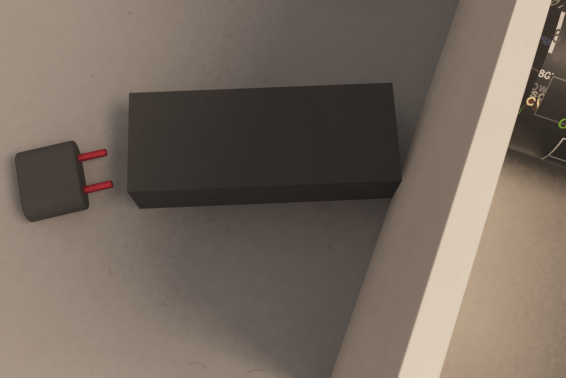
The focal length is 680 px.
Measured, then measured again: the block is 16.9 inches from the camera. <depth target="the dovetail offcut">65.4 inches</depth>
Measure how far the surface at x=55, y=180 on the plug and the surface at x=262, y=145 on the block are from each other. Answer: approx. 5.4 inches
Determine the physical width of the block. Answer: approx. 3 inches
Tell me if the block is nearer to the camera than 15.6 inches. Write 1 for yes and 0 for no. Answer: 0
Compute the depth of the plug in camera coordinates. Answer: approx. 17.4 inches
